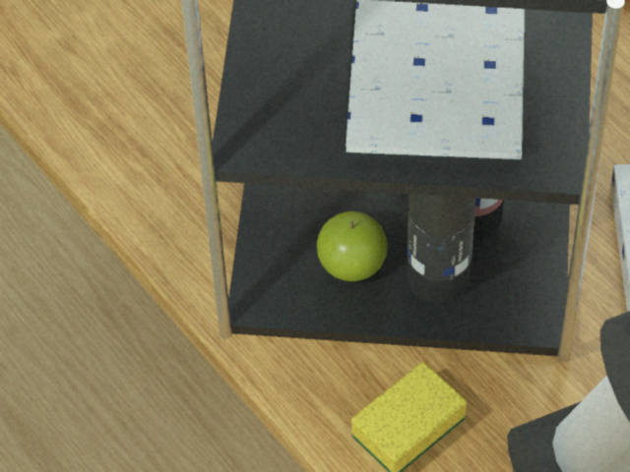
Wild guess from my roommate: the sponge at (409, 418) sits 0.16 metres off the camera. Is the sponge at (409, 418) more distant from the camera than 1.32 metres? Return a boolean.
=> True
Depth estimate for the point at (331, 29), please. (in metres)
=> 1.91
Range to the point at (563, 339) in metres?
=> 1.99
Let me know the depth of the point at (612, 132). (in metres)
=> 2.17
